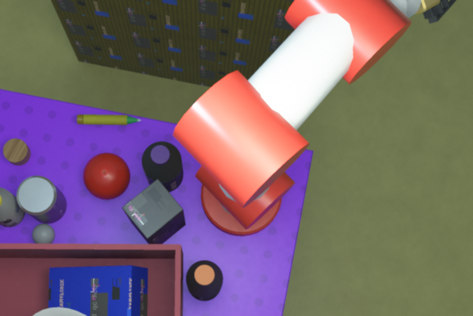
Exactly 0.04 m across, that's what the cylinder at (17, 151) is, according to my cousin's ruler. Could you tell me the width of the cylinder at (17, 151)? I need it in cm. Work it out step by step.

Real size ≈ 4.0 cm, as given
No estimate is needed, so the answer is 4.0 cm.
